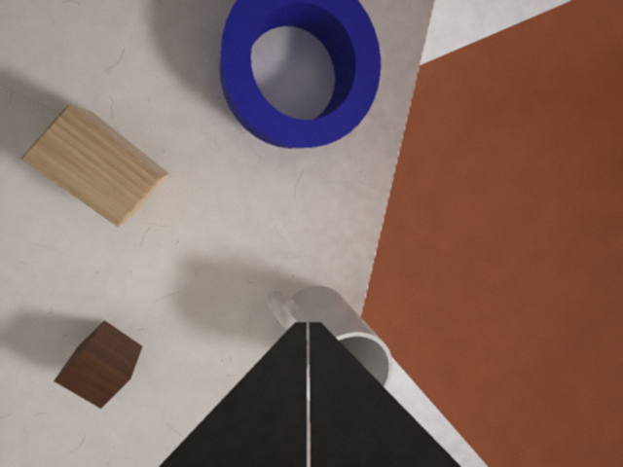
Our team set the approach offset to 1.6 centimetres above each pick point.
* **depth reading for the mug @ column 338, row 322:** 26.6 centimetres
